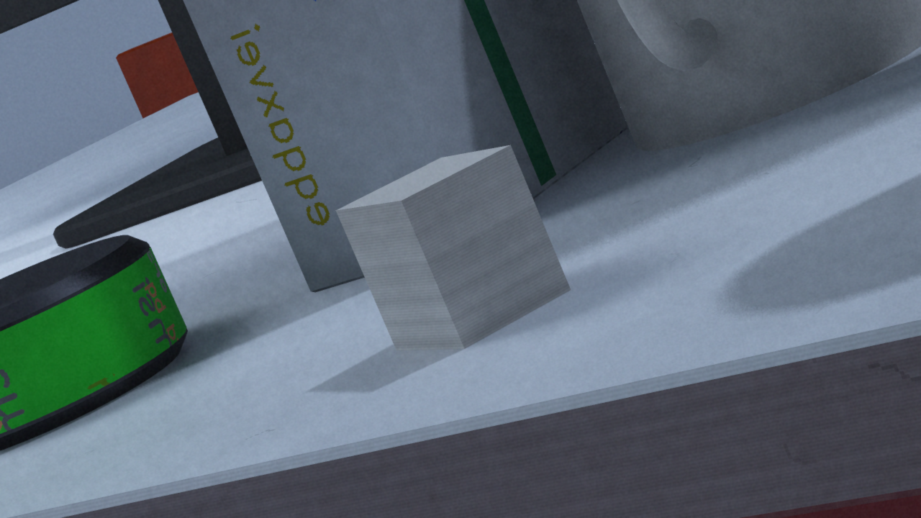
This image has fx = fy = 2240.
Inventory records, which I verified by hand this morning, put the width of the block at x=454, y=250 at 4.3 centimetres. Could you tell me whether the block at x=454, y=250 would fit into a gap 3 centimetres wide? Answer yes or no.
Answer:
no
